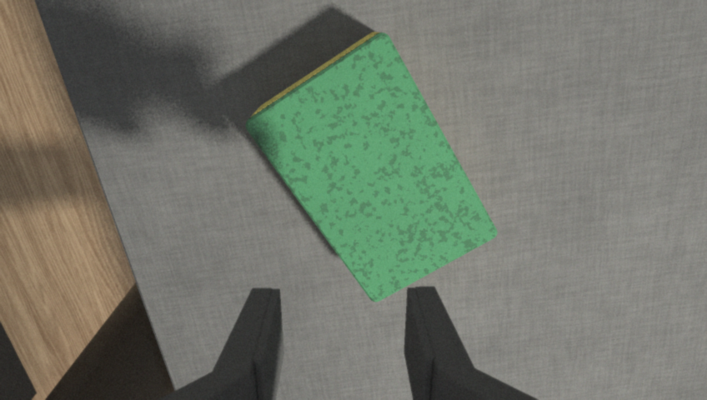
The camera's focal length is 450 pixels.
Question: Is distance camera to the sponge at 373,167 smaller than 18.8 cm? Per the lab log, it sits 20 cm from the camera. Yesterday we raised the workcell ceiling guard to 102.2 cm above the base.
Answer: No

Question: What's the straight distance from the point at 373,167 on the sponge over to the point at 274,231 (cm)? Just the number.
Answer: 8.1

